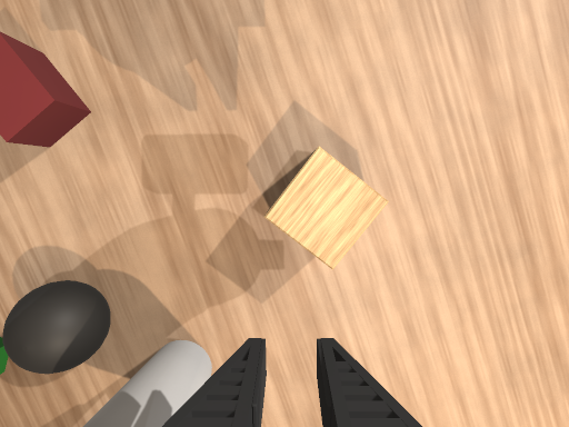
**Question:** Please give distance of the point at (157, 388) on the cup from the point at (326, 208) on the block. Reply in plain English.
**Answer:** I'd say 5.9 inches.

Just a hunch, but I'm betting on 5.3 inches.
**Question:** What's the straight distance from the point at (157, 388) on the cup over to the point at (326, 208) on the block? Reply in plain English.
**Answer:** Around 5.9 inches.

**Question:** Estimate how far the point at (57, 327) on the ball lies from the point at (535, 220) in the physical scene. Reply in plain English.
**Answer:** 13.7 inches

